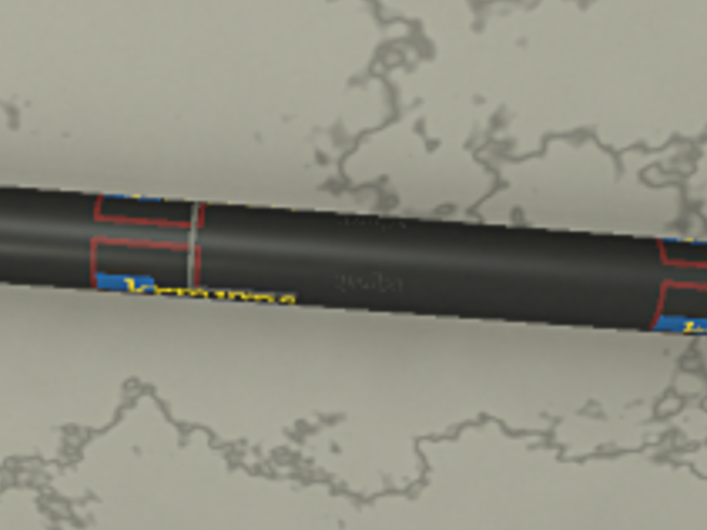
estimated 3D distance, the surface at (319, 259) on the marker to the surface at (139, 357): 3.3 centimeters.
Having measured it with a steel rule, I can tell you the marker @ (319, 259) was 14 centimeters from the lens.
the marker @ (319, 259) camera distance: 14 centimeters.
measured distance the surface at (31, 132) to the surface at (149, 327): 2.8 centimeters.
